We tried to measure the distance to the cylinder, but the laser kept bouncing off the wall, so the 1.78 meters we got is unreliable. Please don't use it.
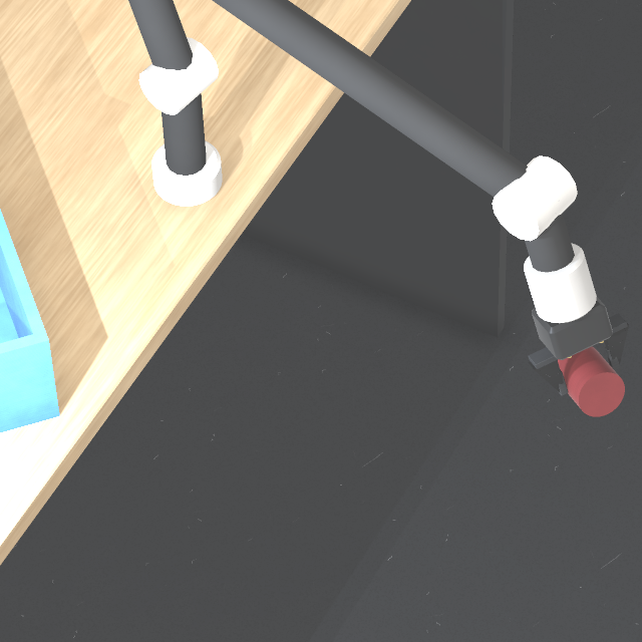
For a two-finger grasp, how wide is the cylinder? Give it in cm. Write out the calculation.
Distance ~ 316.2 cm
Edges: (571, 357), (613, 408)
Span in the image = sqrt((613 - 571)**2 + (408 - 357)**2) = 66 px
Focal length ~ 3310 px
Real span = distance * span in the image / focal length = 316.2 * 66 / 3310 = 6.3 cm
